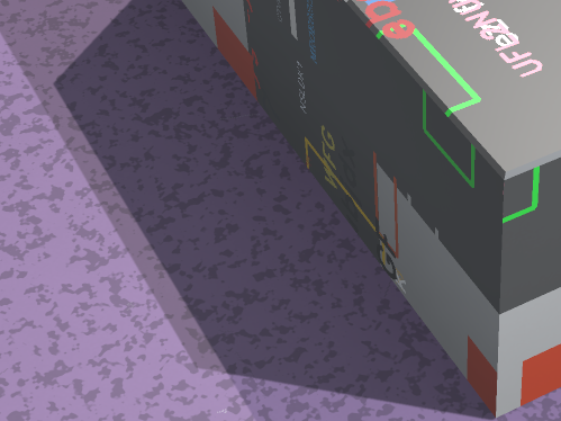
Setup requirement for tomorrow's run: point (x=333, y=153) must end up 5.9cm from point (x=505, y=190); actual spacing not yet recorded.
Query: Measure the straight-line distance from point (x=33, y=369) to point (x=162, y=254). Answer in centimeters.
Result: 3.7 cm
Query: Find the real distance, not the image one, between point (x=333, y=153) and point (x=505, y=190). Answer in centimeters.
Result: 7.8 cm
